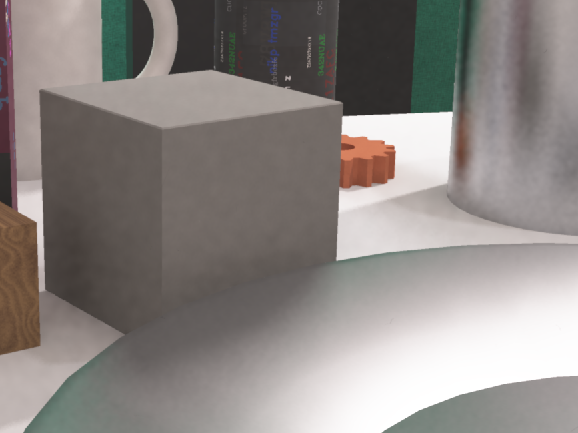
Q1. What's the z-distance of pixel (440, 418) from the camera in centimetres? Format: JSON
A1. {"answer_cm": 26}

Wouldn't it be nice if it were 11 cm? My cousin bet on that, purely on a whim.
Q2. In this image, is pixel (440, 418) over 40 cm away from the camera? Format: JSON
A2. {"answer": false}

